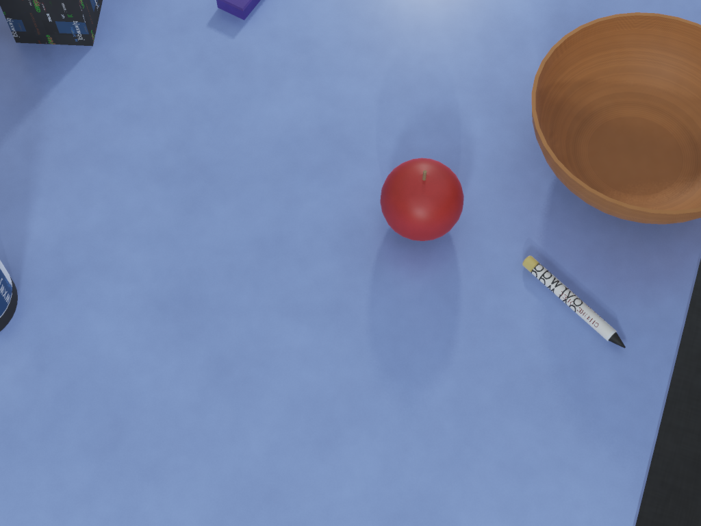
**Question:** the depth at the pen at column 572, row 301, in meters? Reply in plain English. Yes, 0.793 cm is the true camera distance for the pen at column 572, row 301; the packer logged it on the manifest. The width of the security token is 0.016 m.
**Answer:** That 0.793 cm doesn't fit this picture. I'd estimate 0.793 m.

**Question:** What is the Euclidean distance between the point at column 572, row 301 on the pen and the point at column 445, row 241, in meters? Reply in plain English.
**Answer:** The distance is about 0.106 m.

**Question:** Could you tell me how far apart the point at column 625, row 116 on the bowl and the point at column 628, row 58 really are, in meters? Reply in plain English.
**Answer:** roughly 0.046 m

